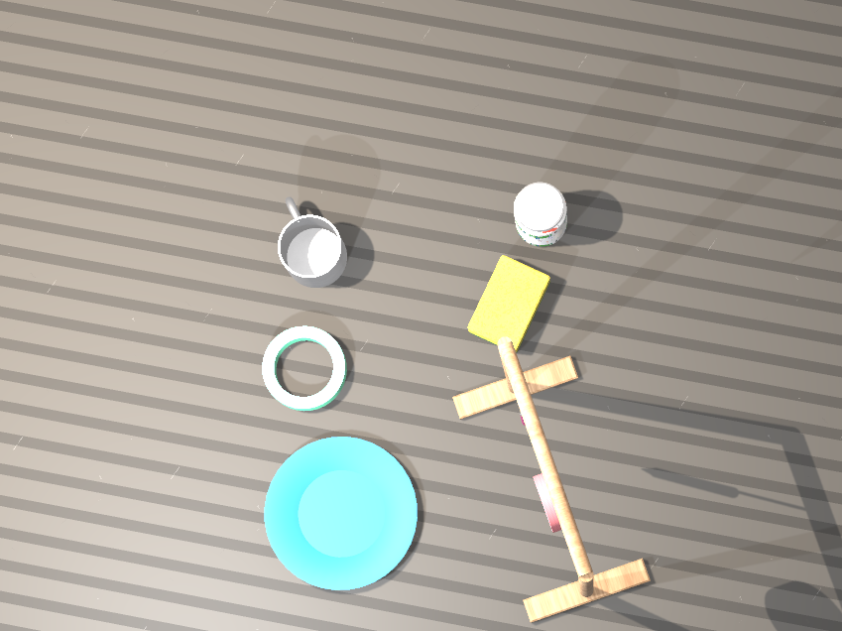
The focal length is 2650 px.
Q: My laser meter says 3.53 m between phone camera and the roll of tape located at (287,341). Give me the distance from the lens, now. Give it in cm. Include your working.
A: Depth = 353.0 cm (given)
There's nothing to calculate: the depth is 353.0 cm.
